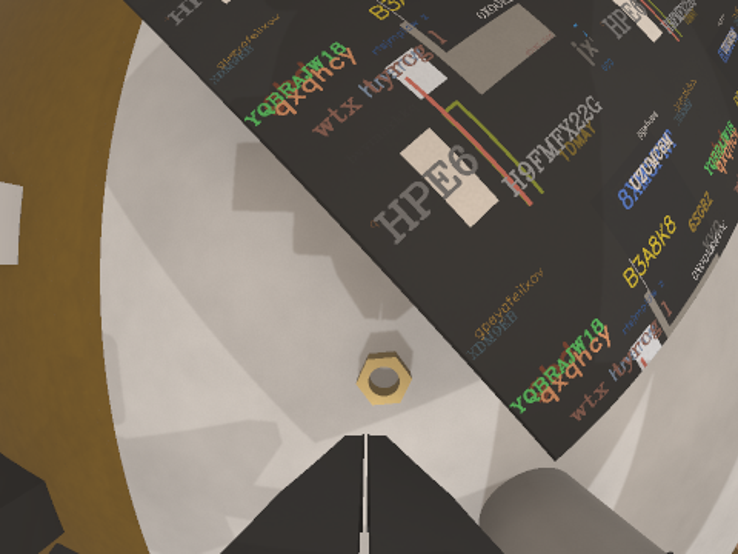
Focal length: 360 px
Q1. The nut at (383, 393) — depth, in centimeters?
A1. about 14 cm

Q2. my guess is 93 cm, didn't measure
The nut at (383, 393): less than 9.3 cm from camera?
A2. no

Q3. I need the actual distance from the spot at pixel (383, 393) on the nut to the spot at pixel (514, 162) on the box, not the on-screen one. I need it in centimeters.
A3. about 10.3 cm

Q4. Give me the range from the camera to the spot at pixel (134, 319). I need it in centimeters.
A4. about 15.2 cm

